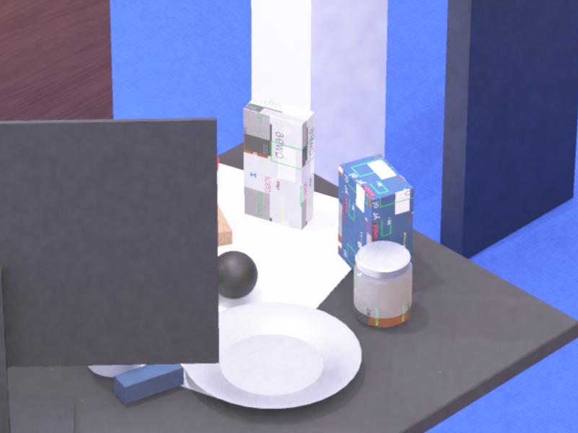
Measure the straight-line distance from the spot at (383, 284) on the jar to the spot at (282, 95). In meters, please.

Around 1.38 m.

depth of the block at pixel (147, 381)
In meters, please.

Around 4.69 m.

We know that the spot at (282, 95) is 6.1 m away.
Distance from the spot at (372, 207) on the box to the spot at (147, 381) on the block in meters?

Around 0.4 m.

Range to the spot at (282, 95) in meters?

6.1 m.

